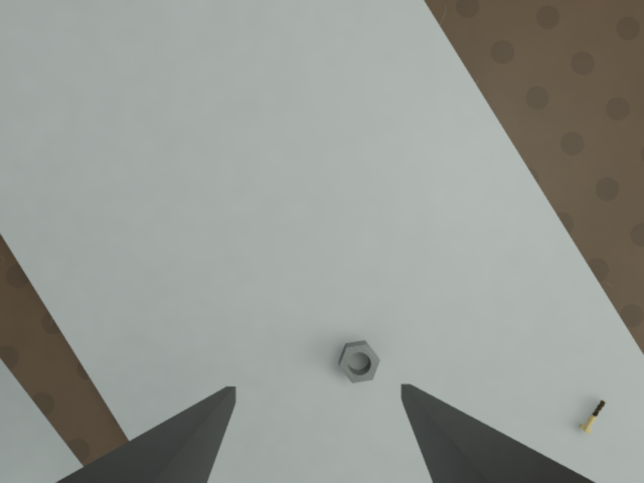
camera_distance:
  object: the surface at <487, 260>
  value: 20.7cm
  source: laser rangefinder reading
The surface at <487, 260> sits 20.7cm from the camera.
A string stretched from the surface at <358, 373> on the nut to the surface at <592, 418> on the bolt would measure 11.4cm.
